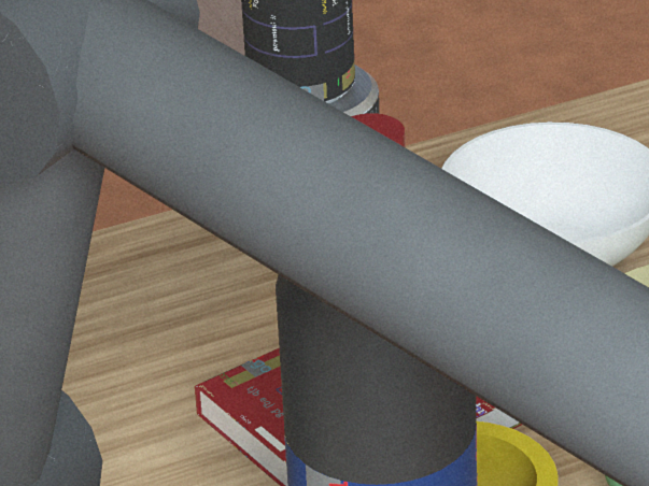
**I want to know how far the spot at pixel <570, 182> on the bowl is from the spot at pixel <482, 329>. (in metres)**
0.722

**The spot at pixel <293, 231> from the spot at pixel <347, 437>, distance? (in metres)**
0.222

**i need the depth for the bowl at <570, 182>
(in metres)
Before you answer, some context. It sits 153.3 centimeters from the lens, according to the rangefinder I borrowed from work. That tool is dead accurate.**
1.533

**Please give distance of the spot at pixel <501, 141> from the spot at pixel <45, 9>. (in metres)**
0.668

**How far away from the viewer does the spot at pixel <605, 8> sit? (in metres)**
3.532

